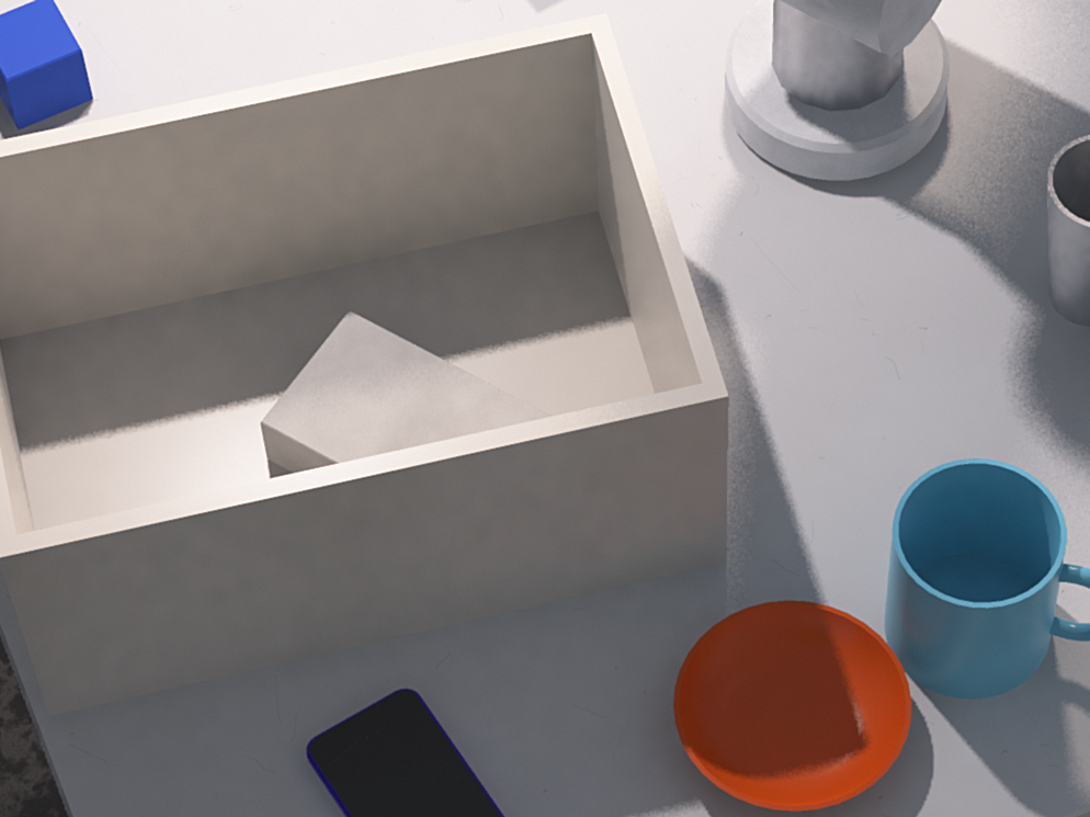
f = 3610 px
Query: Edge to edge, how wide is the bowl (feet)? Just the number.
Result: 0.4
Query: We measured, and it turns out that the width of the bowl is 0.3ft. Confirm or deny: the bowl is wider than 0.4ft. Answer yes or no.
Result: No.
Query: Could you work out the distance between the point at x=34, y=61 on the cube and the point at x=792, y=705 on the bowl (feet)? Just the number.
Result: 1.4
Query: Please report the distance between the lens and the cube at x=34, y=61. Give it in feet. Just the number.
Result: 5.1
